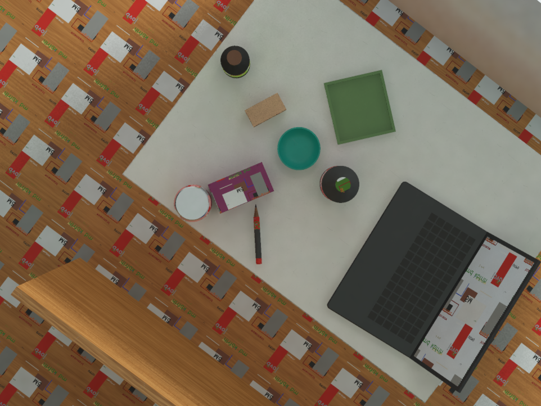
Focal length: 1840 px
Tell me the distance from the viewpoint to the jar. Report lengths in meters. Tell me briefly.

Looks like 3.82 metres.

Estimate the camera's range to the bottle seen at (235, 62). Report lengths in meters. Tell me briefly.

Somewhere near 3.69 metres.

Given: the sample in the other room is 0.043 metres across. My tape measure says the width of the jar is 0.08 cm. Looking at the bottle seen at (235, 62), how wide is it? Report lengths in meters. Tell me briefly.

About 0.06 metres.

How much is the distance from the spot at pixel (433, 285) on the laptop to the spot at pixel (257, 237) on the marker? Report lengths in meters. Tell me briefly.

I'd say 0.39 metres.

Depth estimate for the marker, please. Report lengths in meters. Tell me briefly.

I'd say 3.92 metres.

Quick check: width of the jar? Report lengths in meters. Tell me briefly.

It looks closer to 0.08 metres, so I'd double-check that 0.08 cm.

